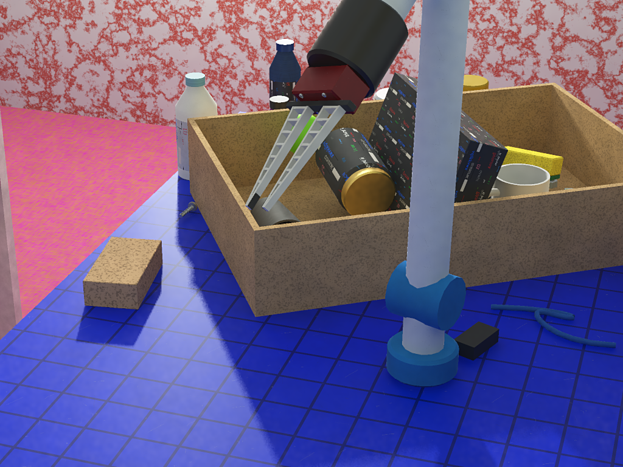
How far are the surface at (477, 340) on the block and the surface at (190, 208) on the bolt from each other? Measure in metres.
0.54 meters
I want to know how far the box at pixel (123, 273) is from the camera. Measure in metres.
1.61 meters
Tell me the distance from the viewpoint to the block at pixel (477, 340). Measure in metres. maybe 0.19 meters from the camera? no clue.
1.5 meters
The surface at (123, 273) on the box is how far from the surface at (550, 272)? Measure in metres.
0.56 meters
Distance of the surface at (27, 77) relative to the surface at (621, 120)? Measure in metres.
2.18 meters
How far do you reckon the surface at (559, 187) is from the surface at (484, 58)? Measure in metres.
2.31 meters
